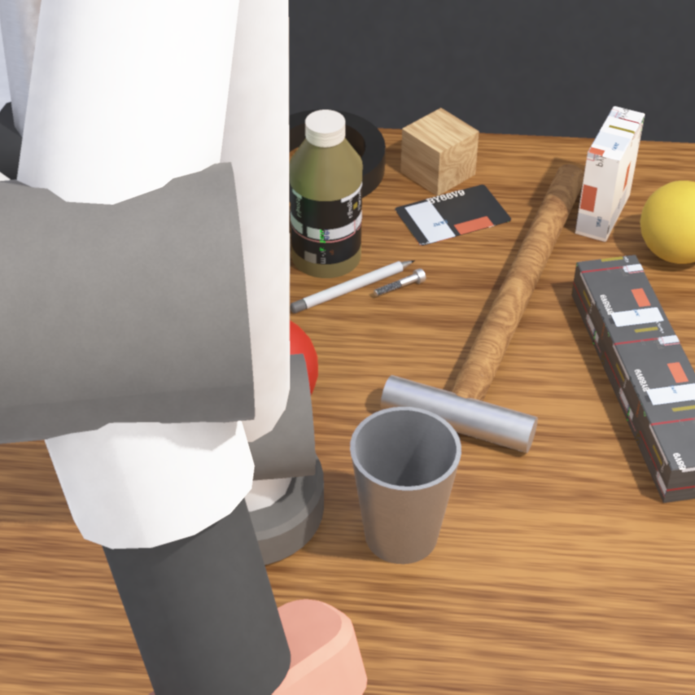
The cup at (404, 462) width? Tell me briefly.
The cup at (404, 462): about 0.064 m.
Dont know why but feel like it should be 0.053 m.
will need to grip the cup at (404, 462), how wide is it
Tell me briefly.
About 0.064 m.
